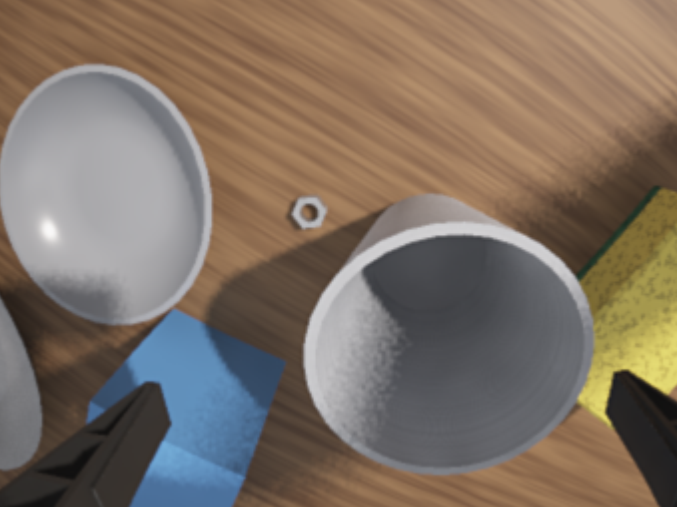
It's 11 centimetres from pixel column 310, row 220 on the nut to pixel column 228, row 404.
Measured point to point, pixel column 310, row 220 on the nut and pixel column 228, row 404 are 11 centimetres apart.
